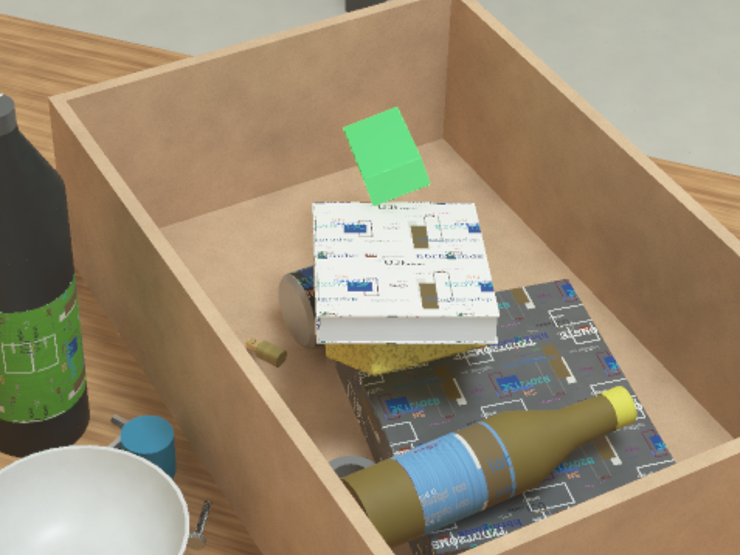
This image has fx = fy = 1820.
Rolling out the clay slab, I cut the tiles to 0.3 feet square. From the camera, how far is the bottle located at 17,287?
The bottle located at 17,287 sits about 4.3 feet away.
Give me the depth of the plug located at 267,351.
About 5 feet.
